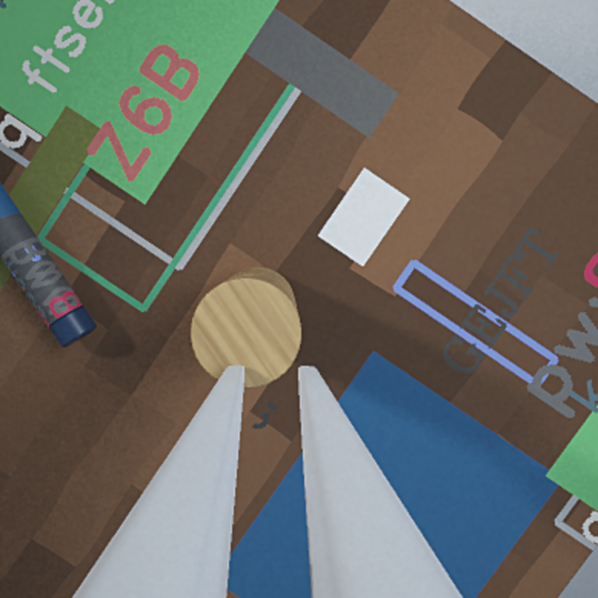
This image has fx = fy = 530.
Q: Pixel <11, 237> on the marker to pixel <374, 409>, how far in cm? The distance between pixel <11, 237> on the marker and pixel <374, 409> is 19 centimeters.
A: 19 cm
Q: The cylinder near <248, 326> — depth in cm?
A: 17.2 cm
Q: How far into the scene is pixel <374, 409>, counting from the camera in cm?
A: 26.7 cm
